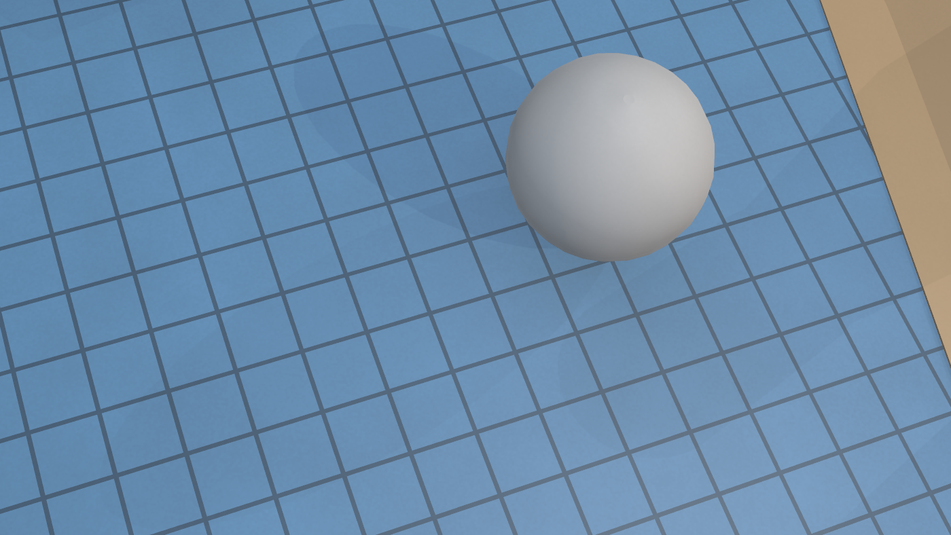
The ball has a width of 1.7 in.
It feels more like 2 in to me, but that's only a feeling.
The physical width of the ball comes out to 1.7 in.
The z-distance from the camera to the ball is 10.7 in.
